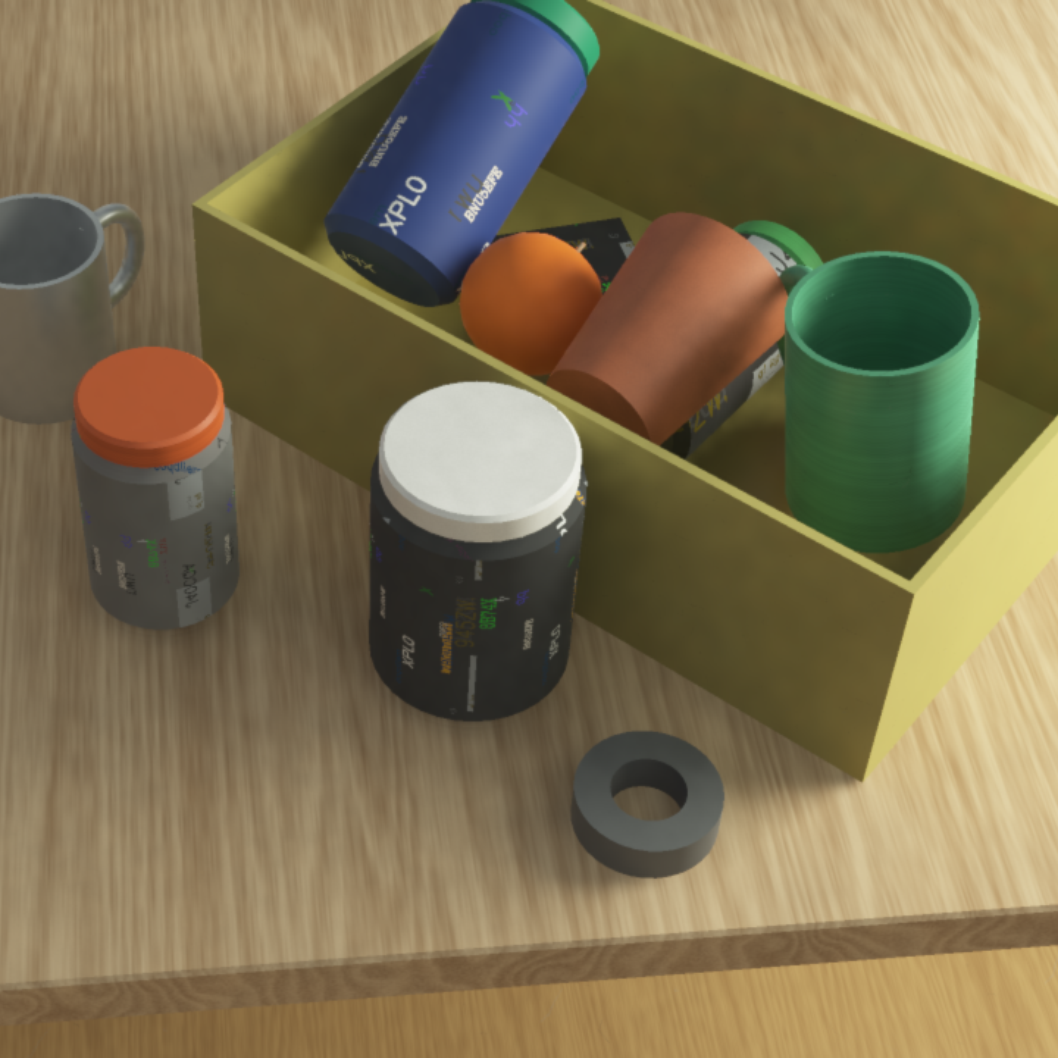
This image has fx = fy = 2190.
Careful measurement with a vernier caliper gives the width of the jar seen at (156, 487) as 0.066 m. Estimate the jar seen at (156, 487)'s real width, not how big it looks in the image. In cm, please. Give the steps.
Real span = 6.6 cm (given)
So the width is 6.6 cm.
